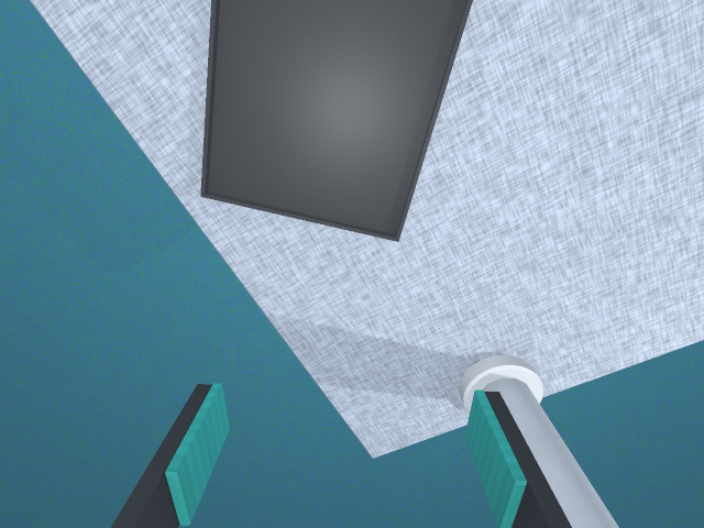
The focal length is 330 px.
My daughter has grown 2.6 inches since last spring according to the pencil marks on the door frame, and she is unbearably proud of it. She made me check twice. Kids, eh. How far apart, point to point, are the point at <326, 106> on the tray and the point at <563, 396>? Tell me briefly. The distance is about 58.8 inches.
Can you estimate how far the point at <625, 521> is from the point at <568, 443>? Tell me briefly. They're about 26.4 inches apart.
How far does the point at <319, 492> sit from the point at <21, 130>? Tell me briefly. Straight line: 69.3 inches.
